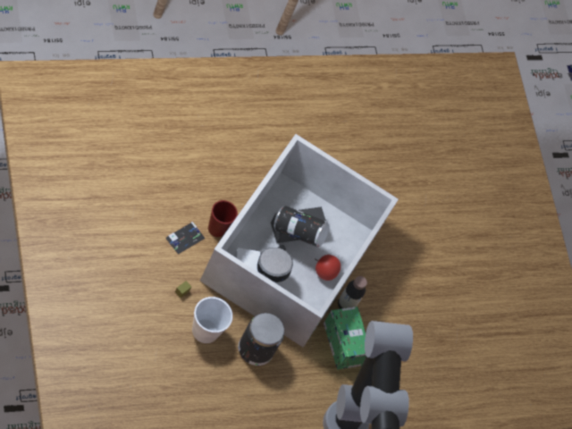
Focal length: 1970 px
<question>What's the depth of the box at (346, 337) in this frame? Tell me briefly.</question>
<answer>Measured from the camera, the box at (346, 337) is 4.73 m away.</answer>
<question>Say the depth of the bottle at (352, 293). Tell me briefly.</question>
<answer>The distance between the lens and the bottle at (352, 293) is 4.77 m.</answer>
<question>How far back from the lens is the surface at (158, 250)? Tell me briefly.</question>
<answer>The z-distance from the camera to the surface at (158, 250) is 4.81 m.</answer>
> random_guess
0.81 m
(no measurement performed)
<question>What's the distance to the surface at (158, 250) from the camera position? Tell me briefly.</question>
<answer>The surface at (158, 250) sits 4.81 m from the camera.</answer>
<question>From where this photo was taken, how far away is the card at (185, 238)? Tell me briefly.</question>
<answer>The z-distance from the camera to the card at (185, 238) is 4.84 m.</answer>
